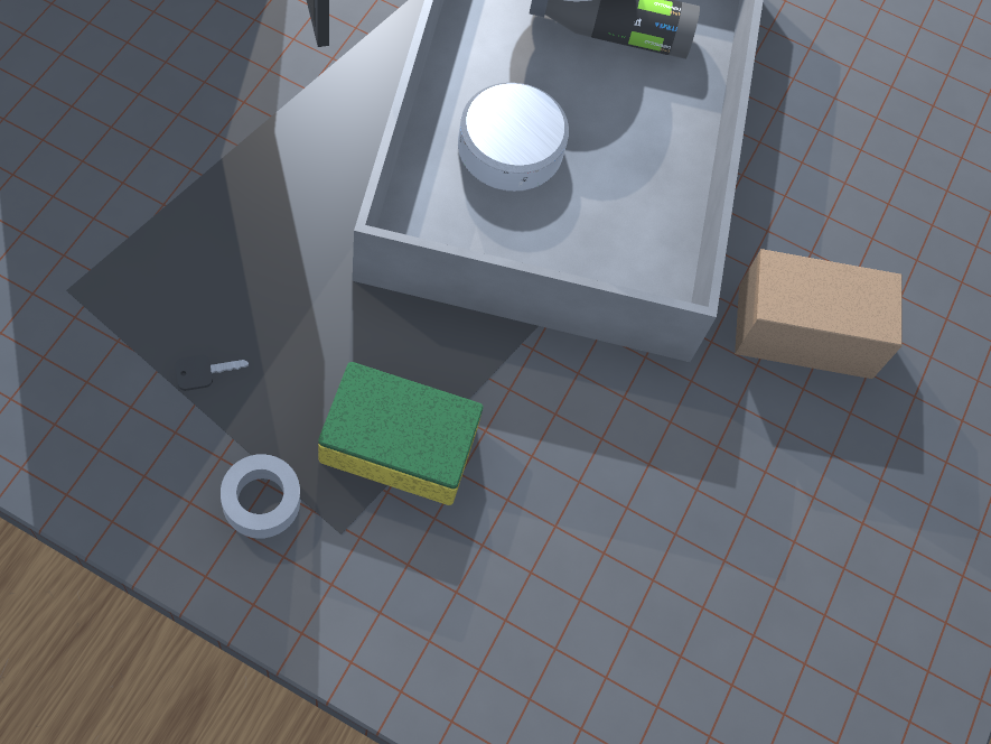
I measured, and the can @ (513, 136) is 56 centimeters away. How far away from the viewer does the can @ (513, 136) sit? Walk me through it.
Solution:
Depth = 56.0 cm (given)
Answer: 56.0 cm
